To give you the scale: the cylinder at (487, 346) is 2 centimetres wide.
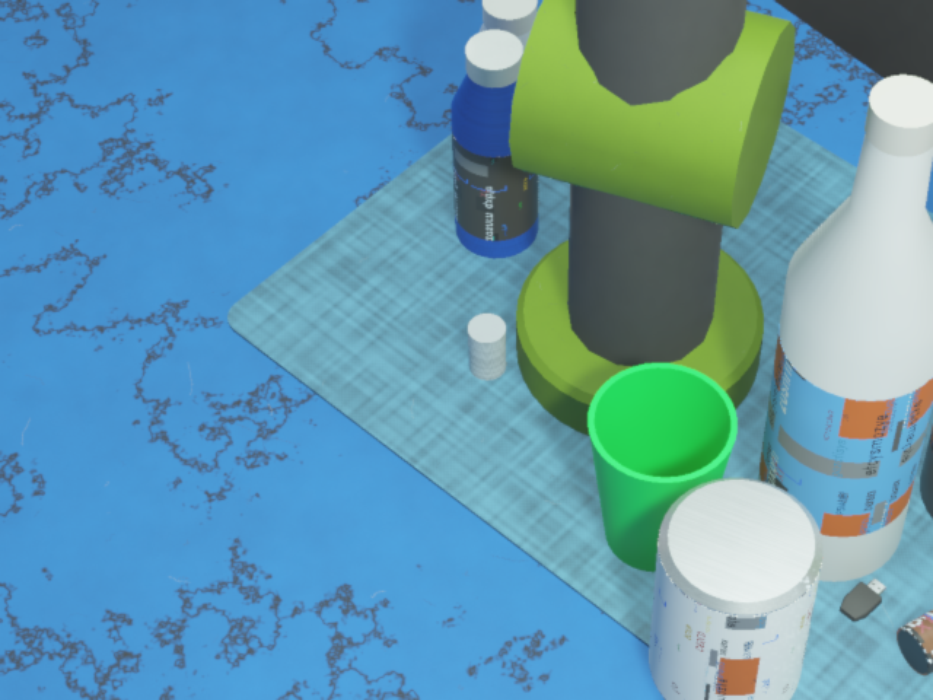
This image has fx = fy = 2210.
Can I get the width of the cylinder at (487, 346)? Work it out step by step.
True size ≈ 2.0 cm (your figure)
Answer: 2.0 cm
